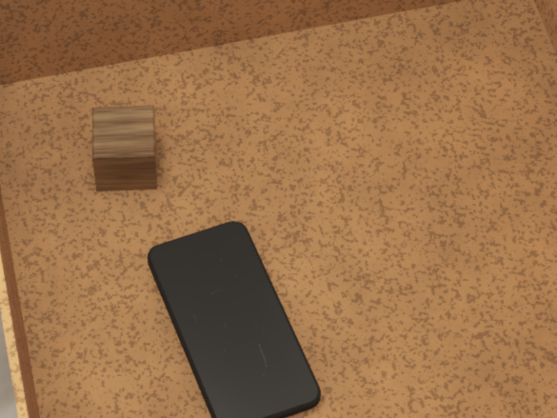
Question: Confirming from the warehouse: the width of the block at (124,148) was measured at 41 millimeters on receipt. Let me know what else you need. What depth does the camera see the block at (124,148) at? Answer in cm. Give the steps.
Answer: True size ~ 4.1 cm (as stated)
Endpoints: (92, 149), (156, 147)
Size in the image = sqrt((156 - 92)**2 + (149 - 147)**2) = 64 px
Focal length ~ 1610 px
Distance from the camera = focal length * true size / size in the image = 1610 * 4.1 / 64 = 103.1 cm
